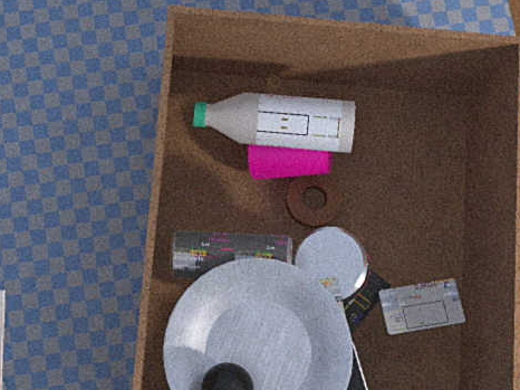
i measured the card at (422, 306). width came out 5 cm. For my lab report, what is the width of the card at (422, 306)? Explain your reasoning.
Actual size ≈ 5.0 cm (your figure)
So the width is 5.0 cm.
